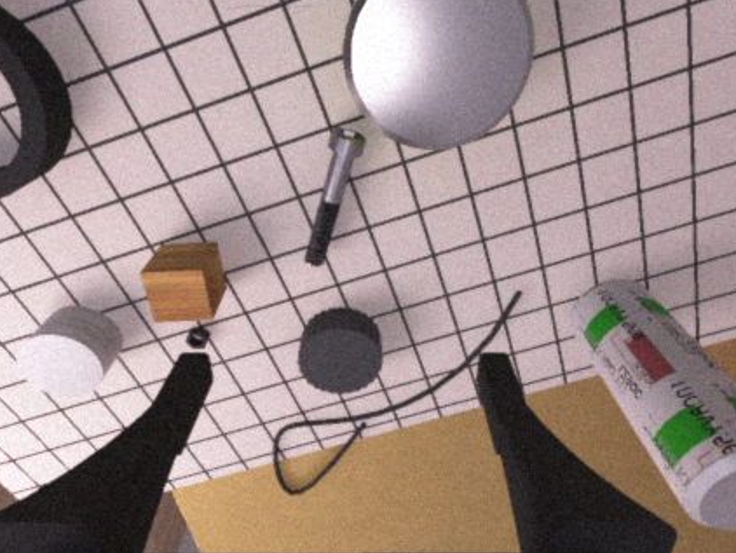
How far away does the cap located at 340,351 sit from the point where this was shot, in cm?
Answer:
30.5 cm.
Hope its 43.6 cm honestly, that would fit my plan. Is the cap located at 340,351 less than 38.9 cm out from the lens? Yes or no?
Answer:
Yes.
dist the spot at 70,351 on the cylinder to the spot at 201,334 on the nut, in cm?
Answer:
7.2 cm.
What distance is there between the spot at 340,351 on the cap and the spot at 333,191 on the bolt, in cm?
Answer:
10.3 cm.
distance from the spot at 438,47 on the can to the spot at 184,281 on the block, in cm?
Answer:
17.5 cm.
